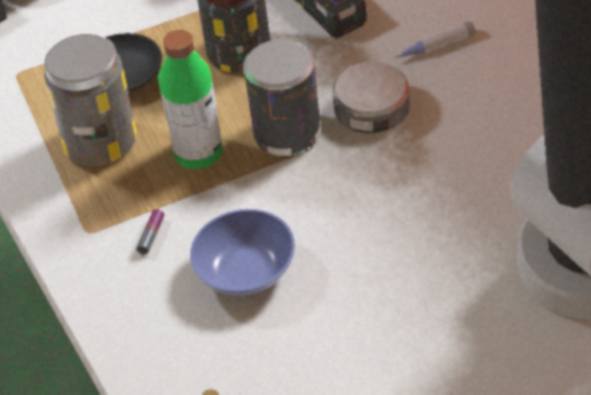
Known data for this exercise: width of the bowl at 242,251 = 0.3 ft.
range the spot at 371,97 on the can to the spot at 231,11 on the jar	0.5 ft.
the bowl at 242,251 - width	0.3 ft.
